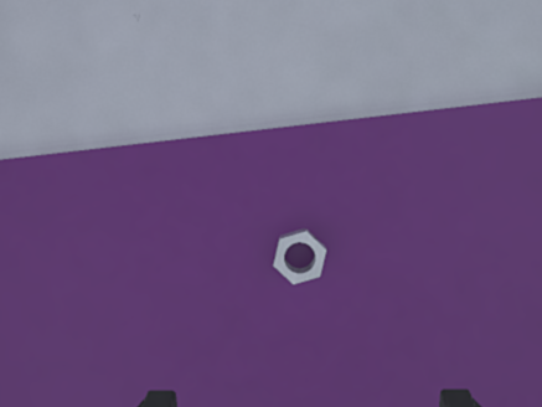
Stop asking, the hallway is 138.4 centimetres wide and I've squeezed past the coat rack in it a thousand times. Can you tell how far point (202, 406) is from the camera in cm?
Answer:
20.3 centimetres
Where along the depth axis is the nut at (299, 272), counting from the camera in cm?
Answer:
19.1 centimetres
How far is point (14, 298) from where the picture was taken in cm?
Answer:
20.2 centimetres
